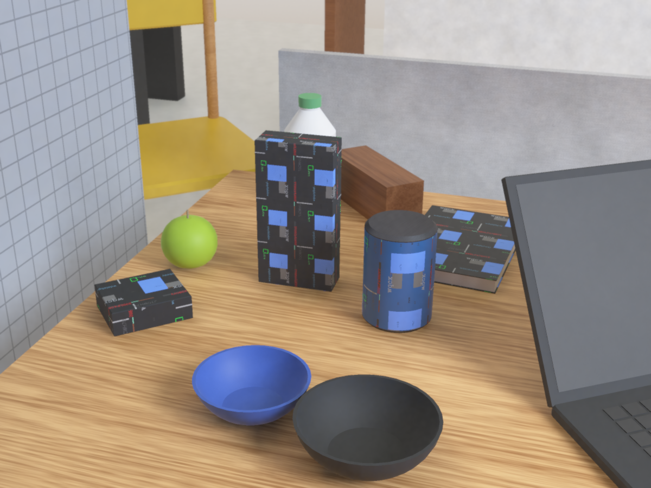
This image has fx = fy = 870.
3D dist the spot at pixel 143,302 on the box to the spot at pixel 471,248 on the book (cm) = 39.5
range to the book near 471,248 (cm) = 104.7
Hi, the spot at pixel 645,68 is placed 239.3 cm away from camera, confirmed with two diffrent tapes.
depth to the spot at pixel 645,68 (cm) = 239.3
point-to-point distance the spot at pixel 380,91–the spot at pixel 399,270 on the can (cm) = 66.7
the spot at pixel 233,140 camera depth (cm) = 205.8
